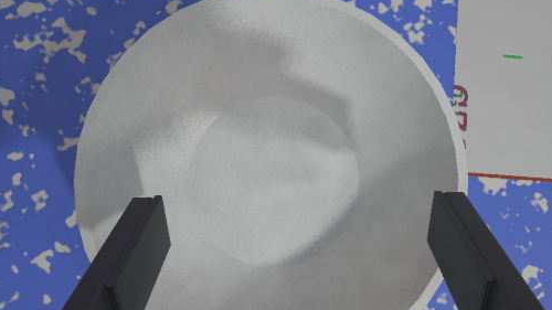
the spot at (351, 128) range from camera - 153 mm
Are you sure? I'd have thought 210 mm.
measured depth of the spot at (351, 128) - 153 mm
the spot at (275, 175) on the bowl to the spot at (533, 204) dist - 98 mm
